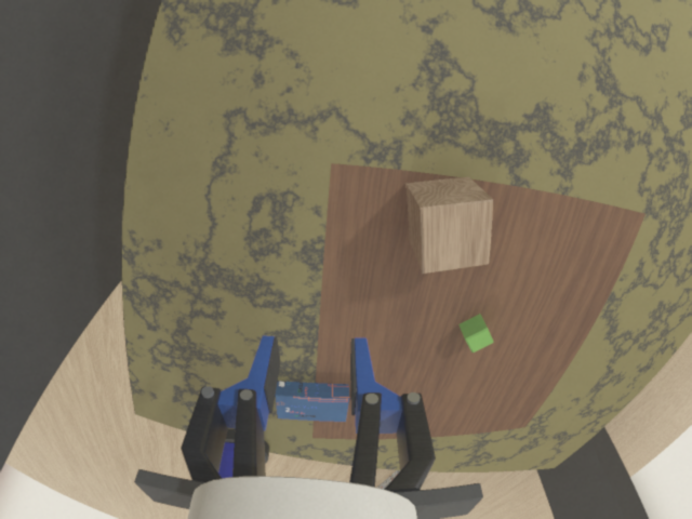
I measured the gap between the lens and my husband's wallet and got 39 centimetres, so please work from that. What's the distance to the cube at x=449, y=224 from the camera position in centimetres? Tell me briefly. The cube at x=449, y=224 sits about 22.3 centimetres away.
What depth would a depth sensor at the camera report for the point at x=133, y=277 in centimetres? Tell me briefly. Its depth is about 29.6 centimetres.
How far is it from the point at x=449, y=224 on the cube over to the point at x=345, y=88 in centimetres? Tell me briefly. That's roughly 11.7 centimetres.
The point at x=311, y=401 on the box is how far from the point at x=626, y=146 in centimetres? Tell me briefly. My estimate is 41.2 centimetres.
